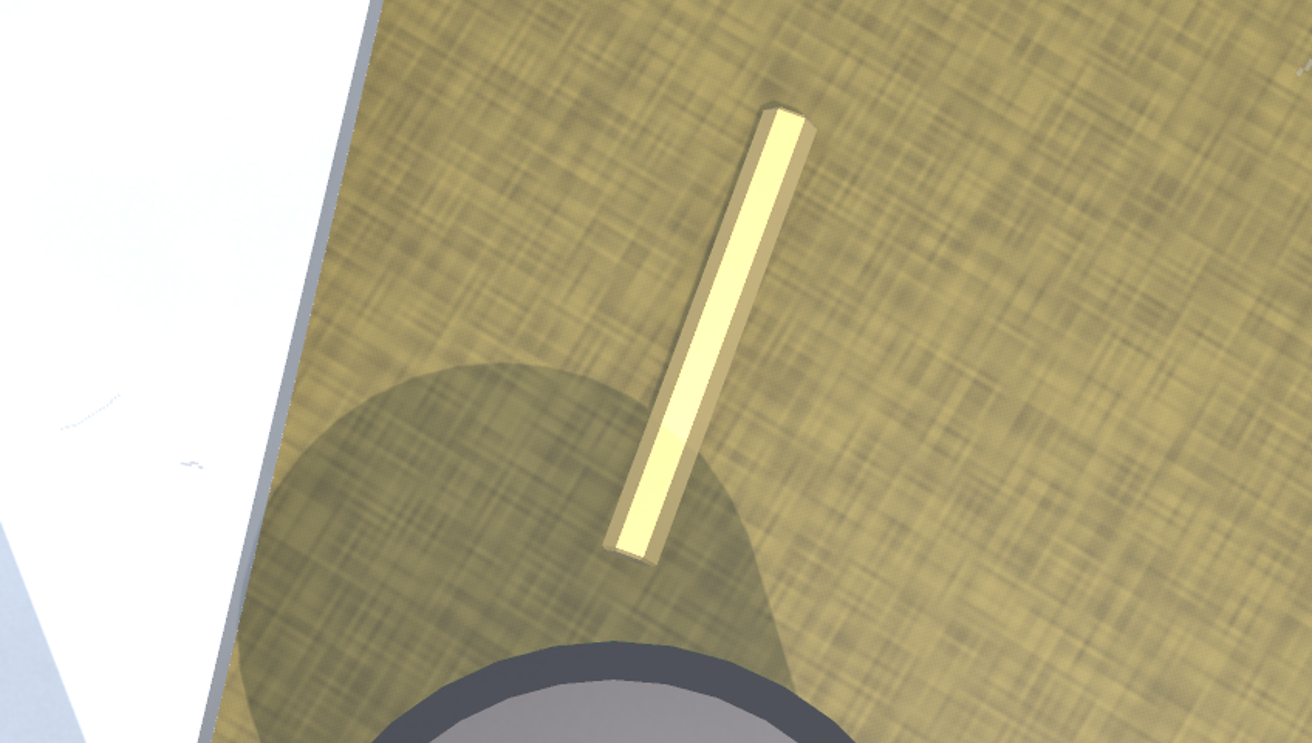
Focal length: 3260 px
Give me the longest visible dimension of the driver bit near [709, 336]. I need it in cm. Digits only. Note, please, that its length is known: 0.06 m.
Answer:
6
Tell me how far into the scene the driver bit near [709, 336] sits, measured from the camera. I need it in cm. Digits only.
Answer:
40.3
